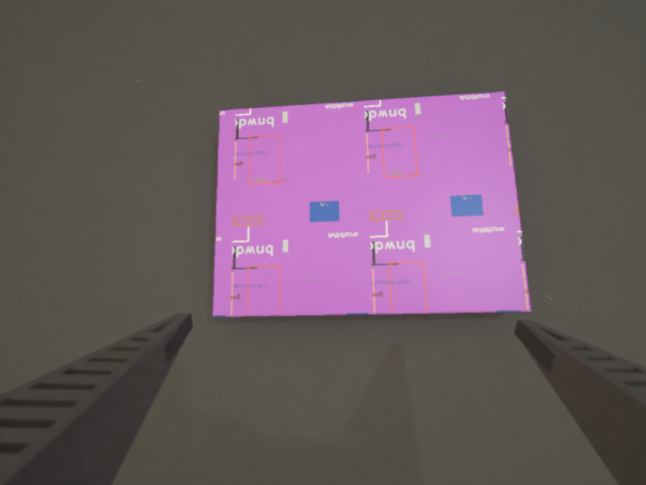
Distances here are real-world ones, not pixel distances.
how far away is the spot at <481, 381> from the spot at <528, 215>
96mm.

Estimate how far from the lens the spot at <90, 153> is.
221mm.

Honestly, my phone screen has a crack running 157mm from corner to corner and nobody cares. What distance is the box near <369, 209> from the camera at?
175mm.

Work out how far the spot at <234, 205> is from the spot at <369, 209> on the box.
72mm.

